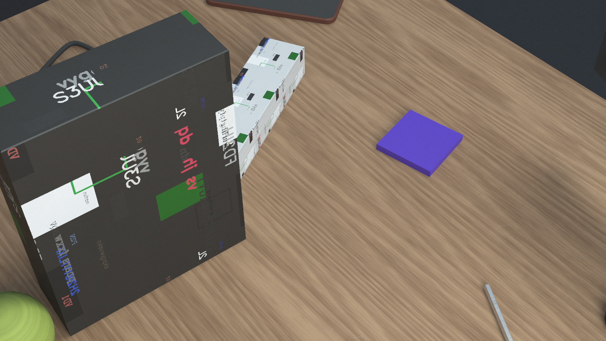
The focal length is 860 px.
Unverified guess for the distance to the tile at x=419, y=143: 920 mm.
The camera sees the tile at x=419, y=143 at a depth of 827 mm.
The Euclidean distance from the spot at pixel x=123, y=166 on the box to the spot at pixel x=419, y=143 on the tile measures 324 mm.
